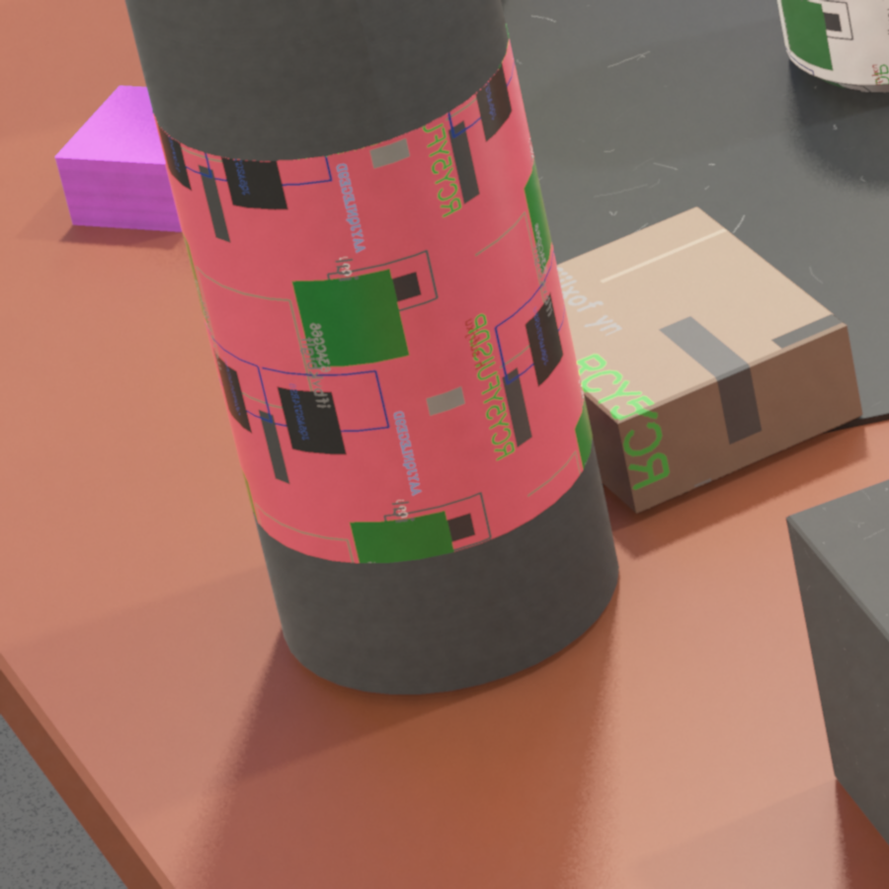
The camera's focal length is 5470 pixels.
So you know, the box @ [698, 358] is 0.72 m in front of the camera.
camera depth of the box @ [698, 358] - 0.72 m.
